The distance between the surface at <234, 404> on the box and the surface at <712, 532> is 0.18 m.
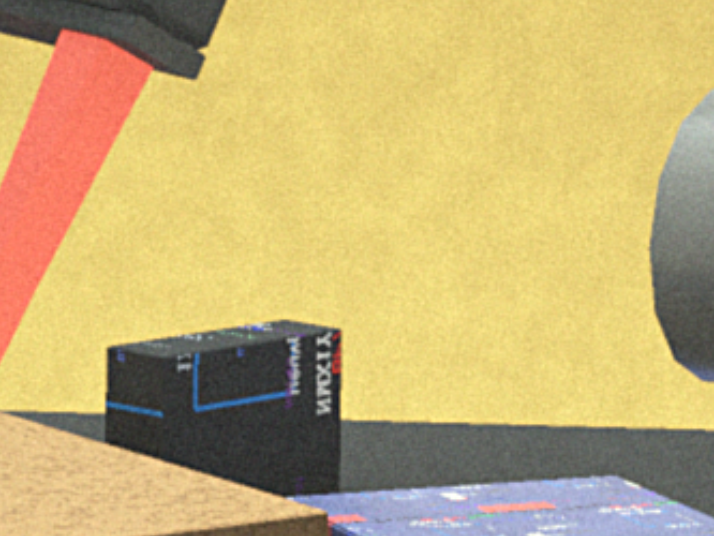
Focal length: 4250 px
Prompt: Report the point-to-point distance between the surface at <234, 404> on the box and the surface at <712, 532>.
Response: 0.18 m.

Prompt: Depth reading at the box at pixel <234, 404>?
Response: 1.52 m.

